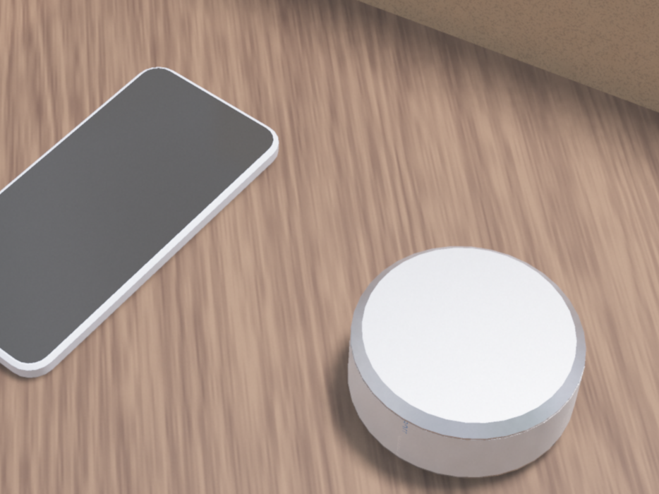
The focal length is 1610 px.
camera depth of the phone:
0.653 metres
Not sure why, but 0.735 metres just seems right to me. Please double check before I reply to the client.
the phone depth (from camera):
0.653 metres
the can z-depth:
0.573 metres
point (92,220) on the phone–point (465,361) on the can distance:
0.169 metres
